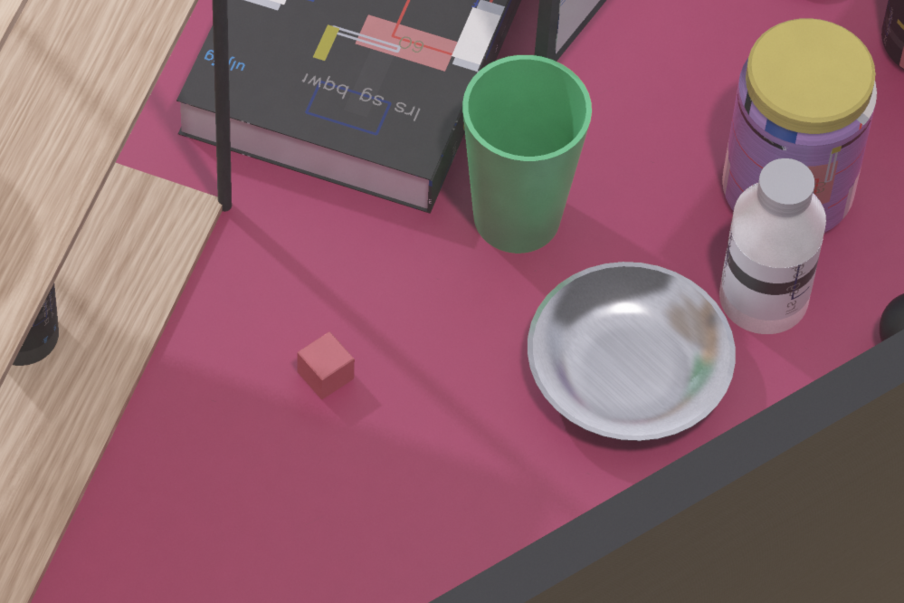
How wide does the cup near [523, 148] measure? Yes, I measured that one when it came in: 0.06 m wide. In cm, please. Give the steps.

Physical span ~ 6.0 cm, as given
So the width is 6.0 cm.
